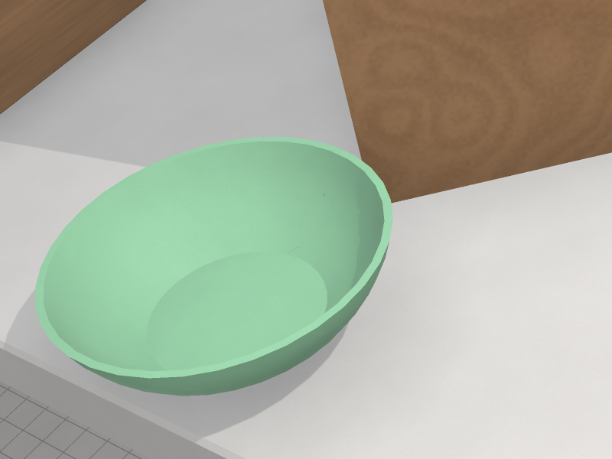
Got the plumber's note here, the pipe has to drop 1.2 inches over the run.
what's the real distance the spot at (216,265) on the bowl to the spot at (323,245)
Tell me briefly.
About 1.7 inches apart.

